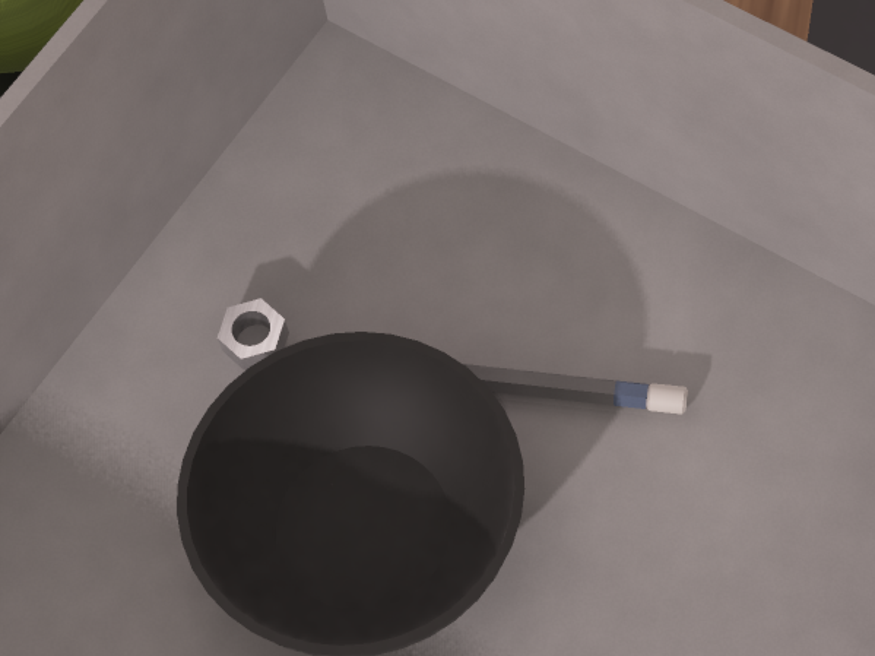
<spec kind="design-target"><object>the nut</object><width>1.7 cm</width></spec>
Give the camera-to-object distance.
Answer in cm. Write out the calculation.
True span ≈ 2.1 cm
Edges: (221, 347), (278, 314)
Span in pixels = √((278 - 221)² + (347 - 314)²) = 66 px
Focal length ≈ 2150 px
Distance from the camera = focal length × true span / span in pixels = 2150 × 2.1 / 66 = 68.4 cm
